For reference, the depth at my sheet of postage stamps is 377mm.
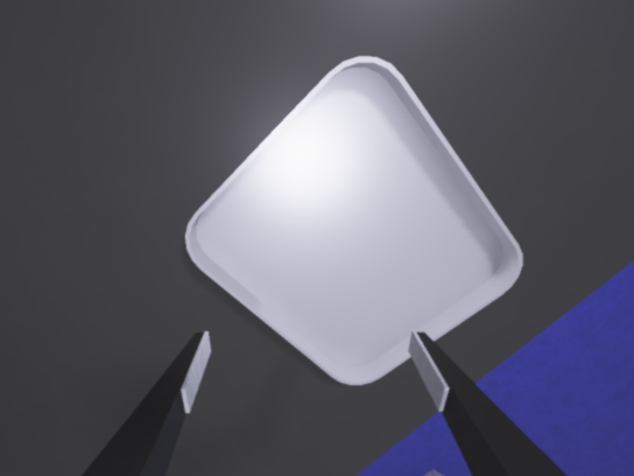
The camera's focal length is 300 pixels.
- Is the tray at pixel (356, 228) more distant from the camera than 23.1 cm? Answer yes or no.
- yes
